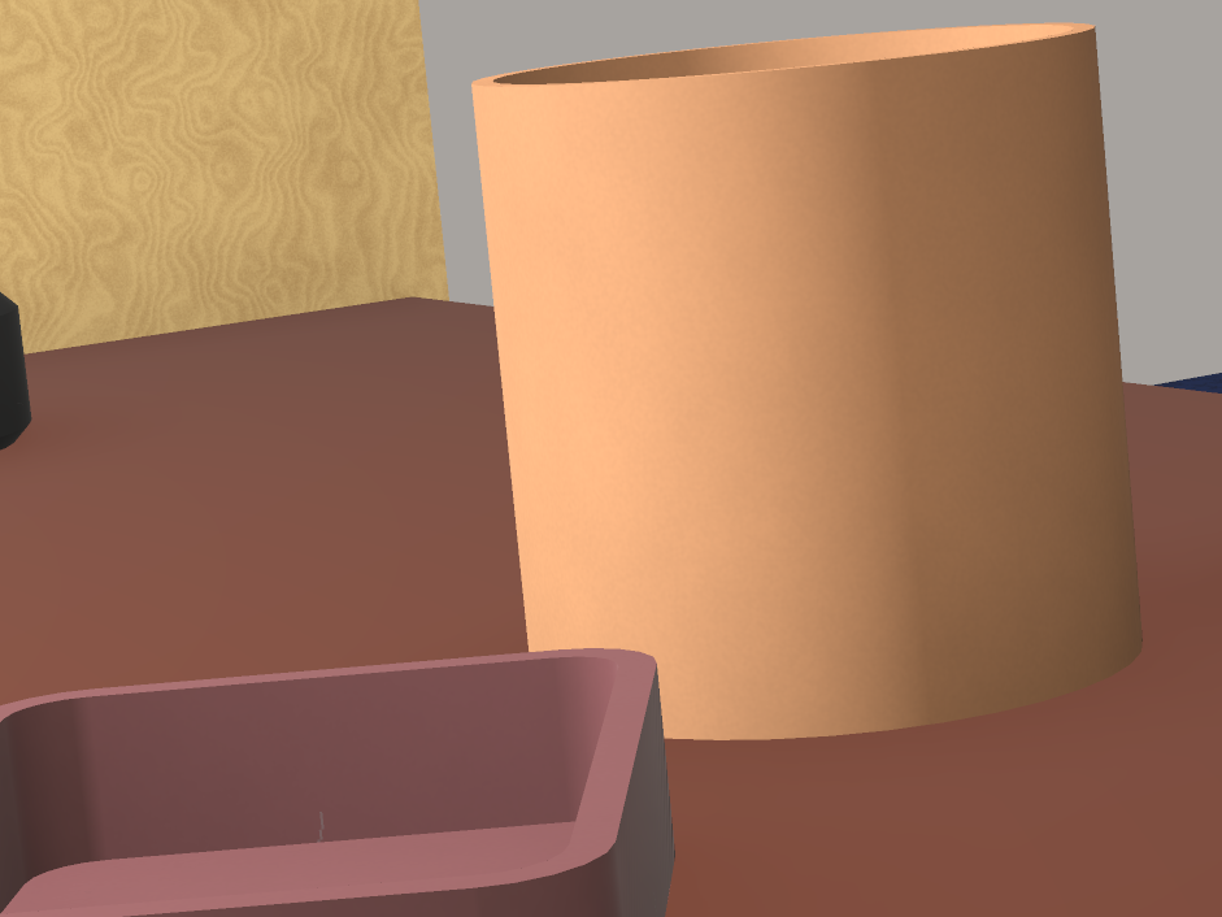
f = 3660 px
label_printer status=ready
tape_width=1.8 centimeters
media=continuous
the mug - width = 8.6 centimeters
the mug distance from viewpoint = 48 centimeters
